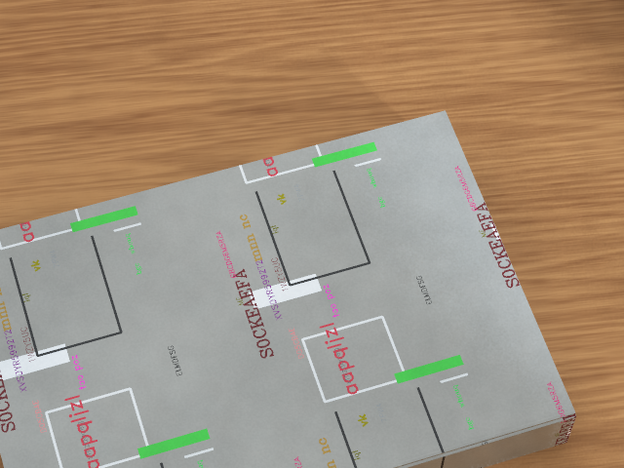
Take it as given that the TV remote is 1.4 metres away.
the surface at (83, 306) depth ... 0.634 metres.
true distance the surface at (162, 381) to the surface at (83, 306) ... 0.041 metres.
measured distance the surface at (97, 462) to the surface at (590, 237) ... 0.207 metres.
